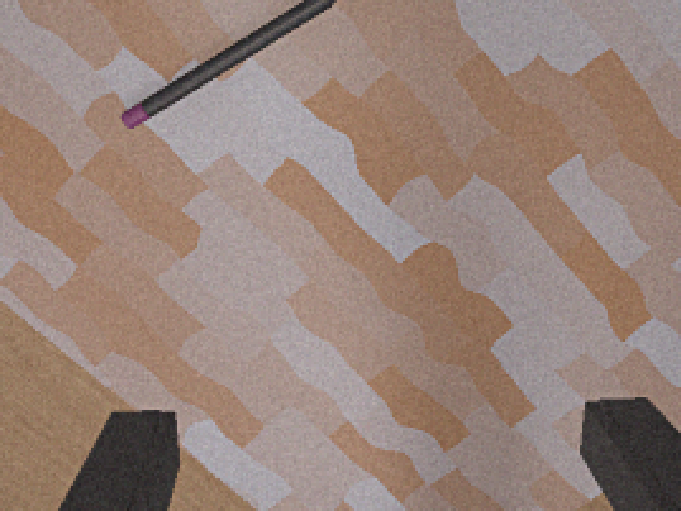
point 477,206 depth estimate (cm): 37.9
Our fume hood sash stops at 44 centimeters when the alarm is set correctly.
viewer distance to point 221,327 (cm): 40
